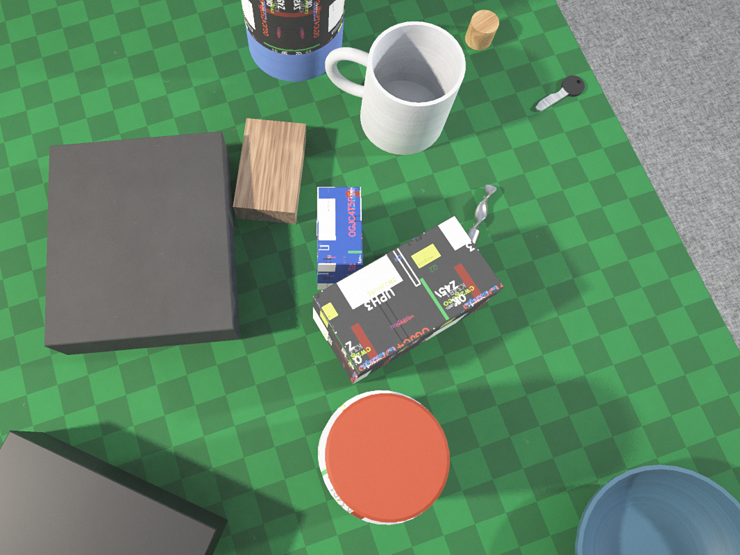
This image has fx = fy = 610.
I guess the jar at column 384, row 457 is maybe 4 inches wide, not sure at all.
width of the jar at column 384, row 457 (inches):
2.8
